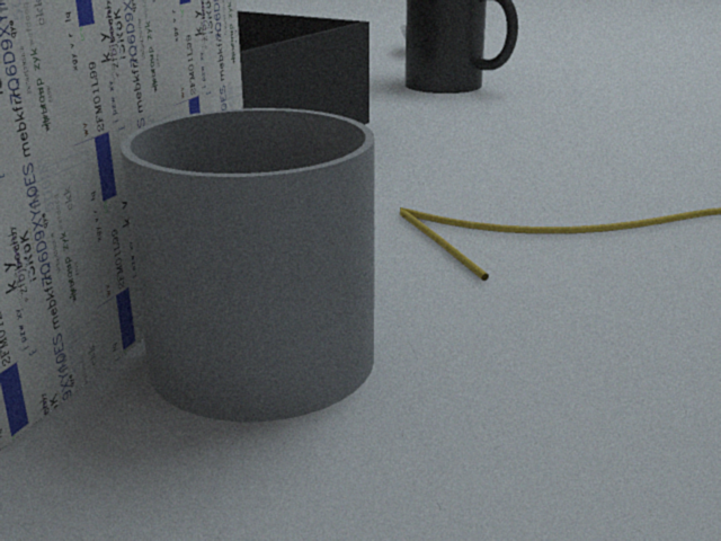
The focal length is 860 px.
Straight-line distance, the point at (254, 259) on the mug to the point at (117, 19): 104mm.
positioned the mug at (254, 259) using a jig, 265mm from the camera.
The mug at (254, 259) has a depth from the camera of 265mm.
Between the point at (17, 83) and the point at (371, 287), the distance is 132mm.
